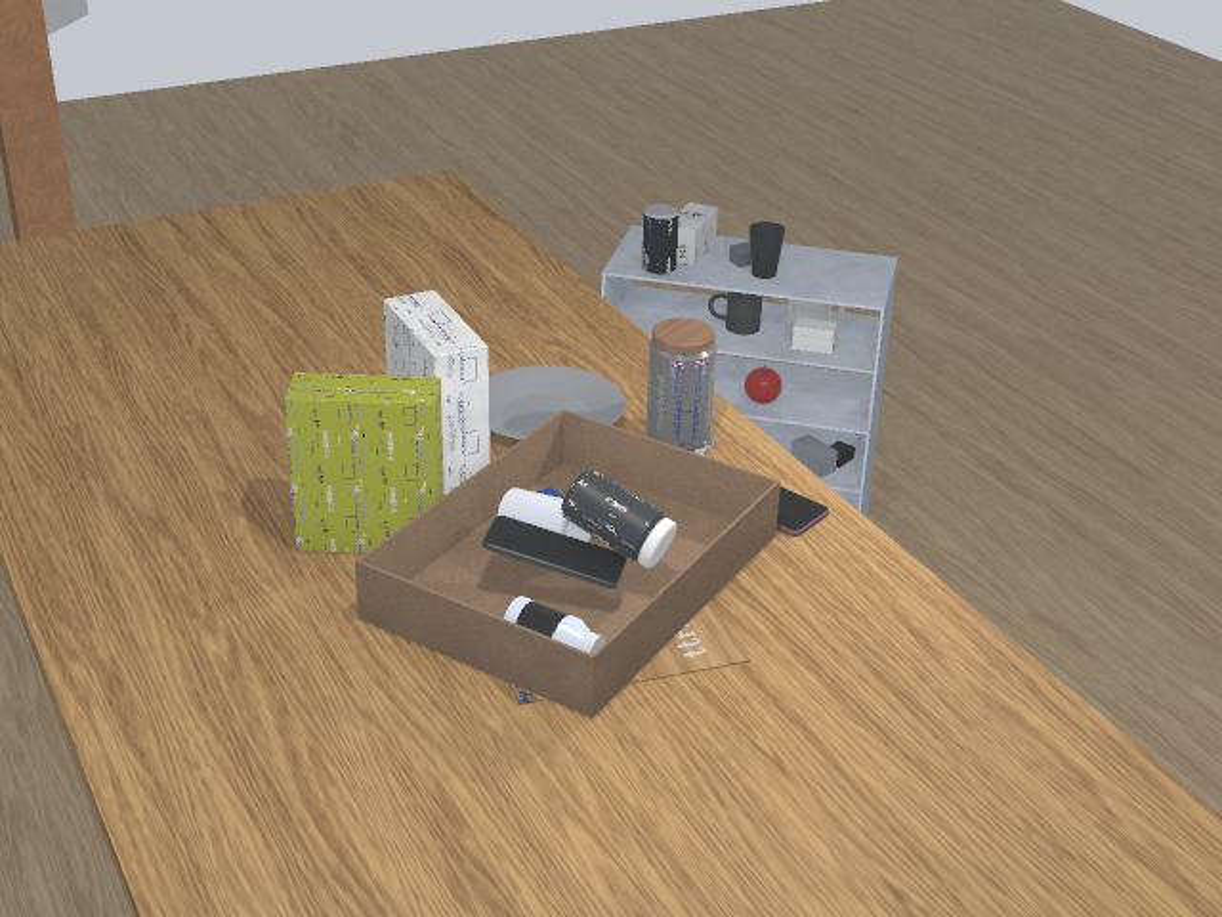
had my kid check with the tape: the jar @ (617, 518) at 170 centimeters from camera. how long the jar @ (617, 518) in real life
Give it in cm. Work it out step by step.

Distance from the camera ≈ 170.0 cm (from the question)
Edges: (569, 488), (665, 547)
Apparent span = √((665 − 569)² + (547 − 488)²) = 113 px
Focal length ≈ 1680 px
Actual span = distance from the camera × apparent span ÷ focal length = 170.0 × 113 ÷ 1680 = 11.4 cm
